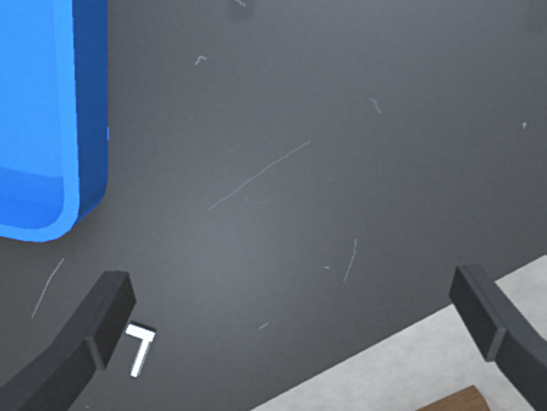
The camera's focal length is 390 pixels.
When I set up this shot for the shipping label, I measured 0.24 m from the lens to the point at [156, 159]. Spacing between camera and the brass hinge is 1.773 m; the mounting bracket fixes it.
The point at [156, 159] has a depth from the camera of 0.24 m.
